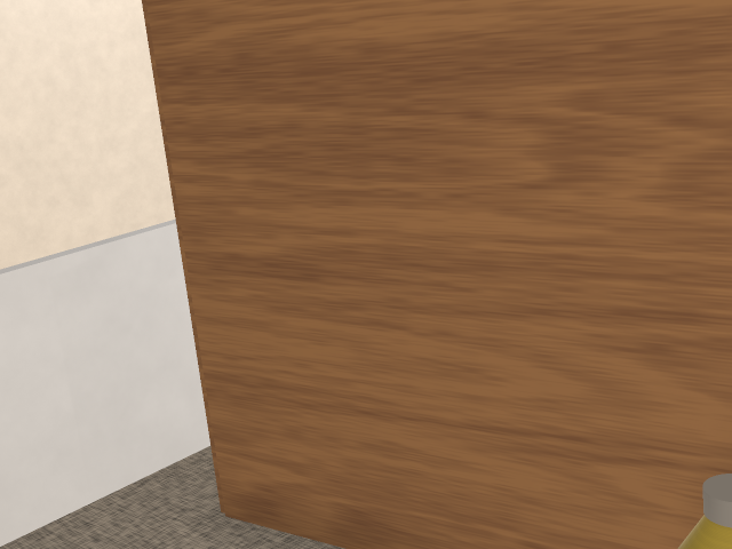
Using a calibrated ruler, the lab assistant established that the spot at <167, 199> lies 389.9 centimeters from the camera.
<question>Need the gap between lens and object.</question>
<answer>389.9 centimeters</answer>
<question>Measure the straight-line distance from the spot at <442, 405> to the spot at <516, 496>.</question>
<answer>7.3 centimeters</answer>
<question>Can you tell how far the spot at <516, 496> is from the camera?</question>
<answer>66.8 centimeters</answer>
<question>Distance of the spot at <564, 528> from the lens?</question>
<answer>65.4 centimeters</answer>
